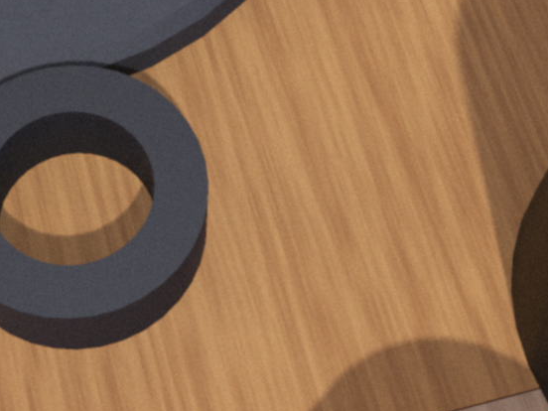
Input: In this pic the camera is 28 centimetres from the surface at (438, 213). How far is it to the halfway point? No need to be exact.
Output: 14 centimetres
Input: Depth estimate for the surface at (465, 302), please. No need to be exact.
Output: 27 centimetres
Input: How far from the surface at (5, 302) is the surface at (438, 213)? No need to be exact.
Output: 9 centimetres
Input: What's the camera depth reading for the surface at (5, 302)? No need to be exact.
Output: 25 centimetres
